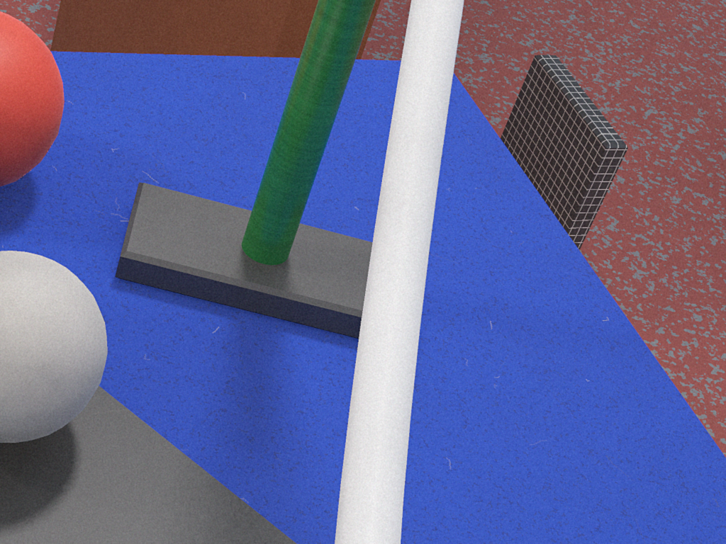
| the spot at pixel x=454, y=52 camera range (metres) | 0.39 |
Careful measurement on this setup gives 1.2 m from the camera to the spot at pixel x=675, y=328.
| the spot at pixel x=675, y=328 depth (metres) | 1.2 |
